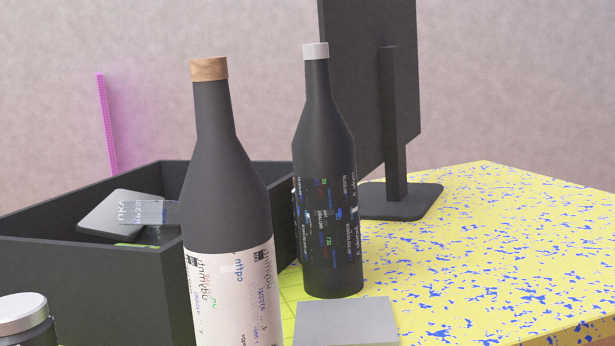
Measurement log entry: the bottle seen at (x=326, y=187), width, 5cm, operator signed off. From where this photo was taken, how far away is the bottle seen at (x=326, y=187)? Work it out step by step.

True size = 5.0 cm, as given
Edges: (293, 173), (356, 169)
Size in the image = sqrt((356 - 293)**2 + (173 - 169)**2) = 63 px
Focal length ~ 610 px
Depth = focal length * true size / size in the image = 610 * 5.0 / 63 = 48.4 cm
